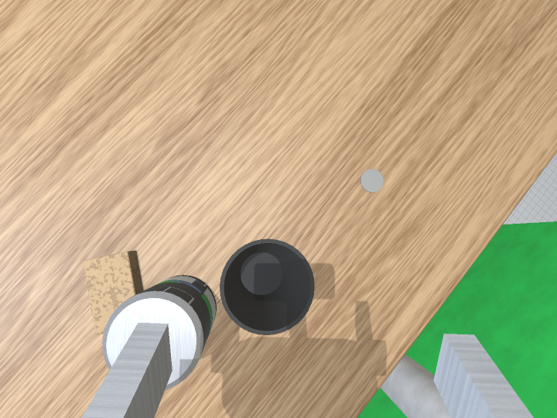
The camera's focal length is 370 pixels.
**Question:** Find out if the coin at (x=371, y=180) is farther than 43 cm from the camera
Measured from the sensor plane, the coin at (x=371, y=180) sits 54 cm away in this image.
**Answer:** yes

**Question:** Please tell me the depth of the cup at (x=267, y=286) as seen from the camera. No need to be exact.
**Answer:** 51 cm

